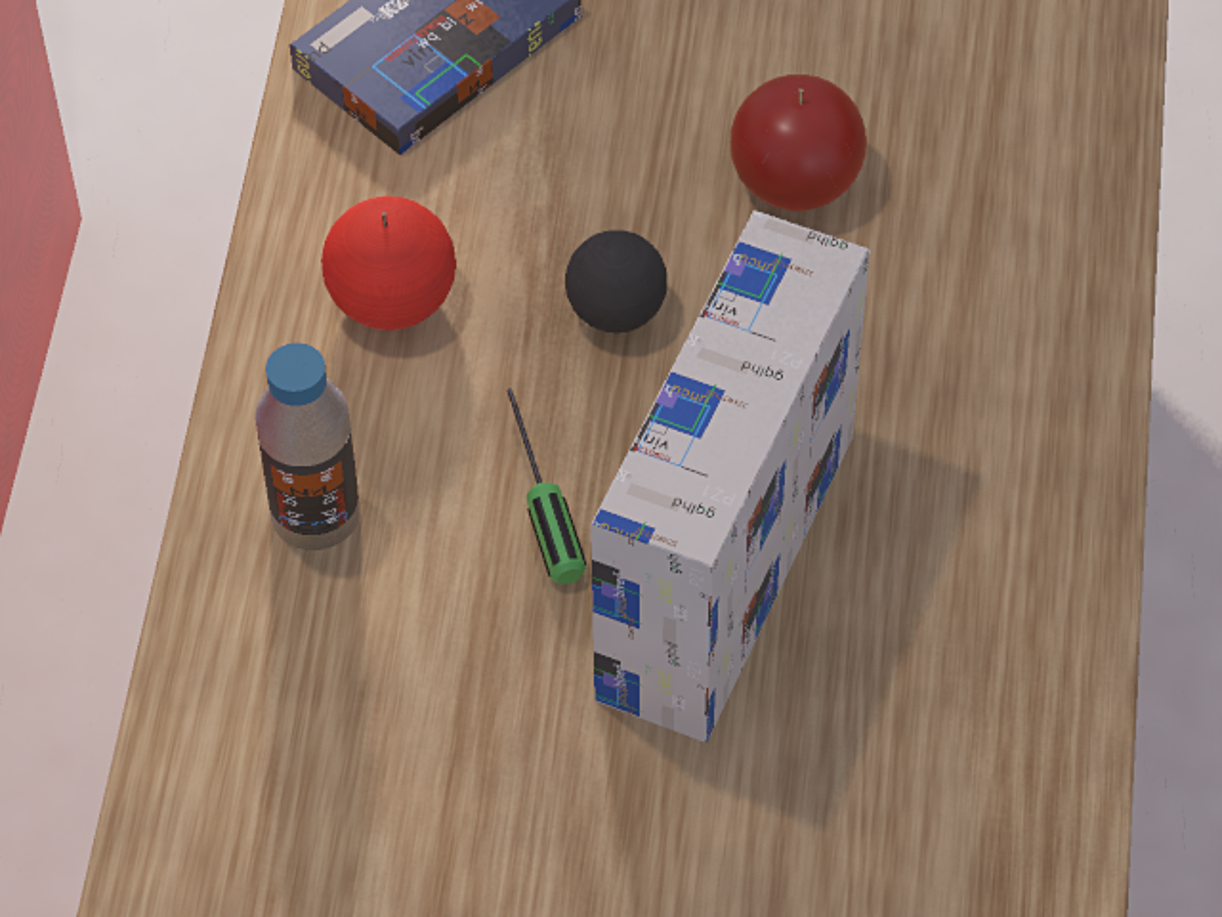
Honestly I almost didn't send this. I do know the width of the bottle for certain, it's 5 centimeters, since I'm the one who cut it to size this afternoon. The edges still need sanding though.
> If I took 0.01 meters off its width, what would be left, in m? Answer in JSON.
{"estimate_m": 0.04}
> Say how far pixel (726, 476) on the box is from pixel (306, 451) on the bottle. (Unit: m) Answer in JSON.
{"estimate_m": 0.24}
